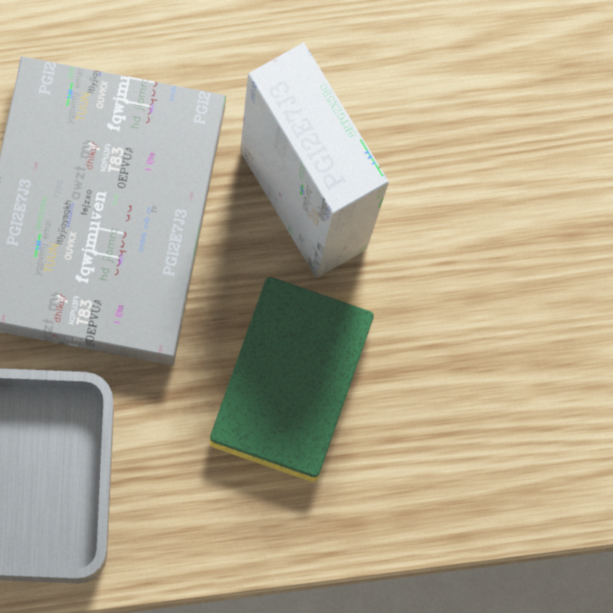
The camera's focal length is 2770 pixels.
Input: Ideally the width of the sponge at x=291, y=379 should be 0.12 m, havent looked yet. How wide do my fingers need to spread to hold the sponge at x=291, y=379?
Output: around 0.07 m
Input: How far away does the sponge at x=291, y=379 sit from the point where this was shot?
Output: around 1.7 m
